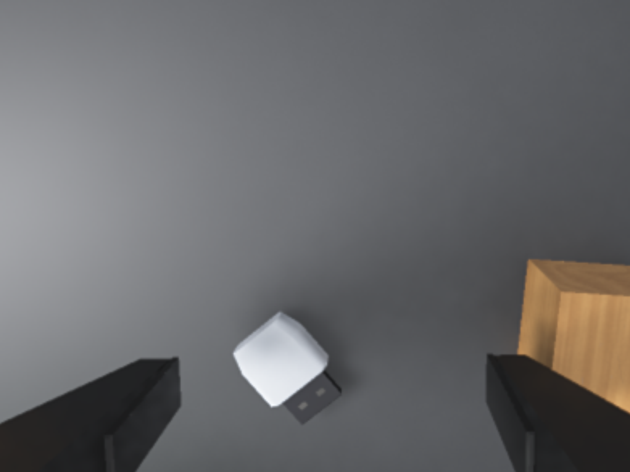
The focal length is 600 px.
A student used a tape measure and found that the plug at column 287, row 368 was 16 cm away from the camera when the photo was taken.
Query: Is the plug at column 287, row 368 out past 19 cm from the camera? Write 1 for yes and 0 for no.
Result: 0
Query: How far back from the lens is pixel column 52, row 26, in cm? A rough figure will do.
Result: 15
